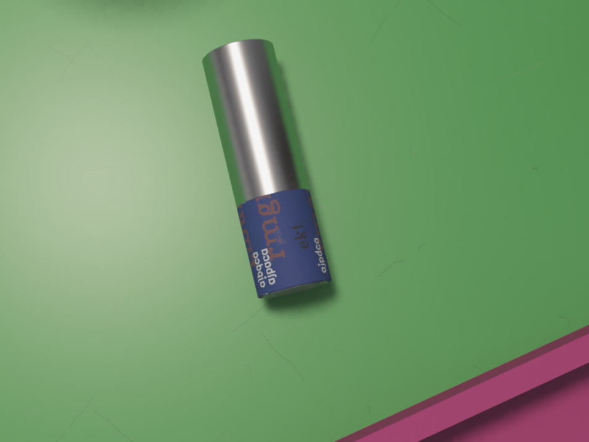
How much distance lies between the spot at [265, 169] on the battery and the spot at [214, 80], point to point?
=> 0.03 m
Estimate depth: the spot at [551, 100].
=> 0.294 m
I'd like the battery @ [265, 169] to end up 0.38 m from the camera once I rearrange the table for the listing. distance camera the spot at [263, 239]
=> 0.265 m
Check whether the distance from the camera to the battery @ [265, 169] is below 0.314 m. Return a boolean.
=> true
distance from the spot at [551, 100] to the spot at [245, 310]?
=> 0.11 m
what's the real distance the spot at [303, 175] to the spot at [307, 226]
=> 0.015 m
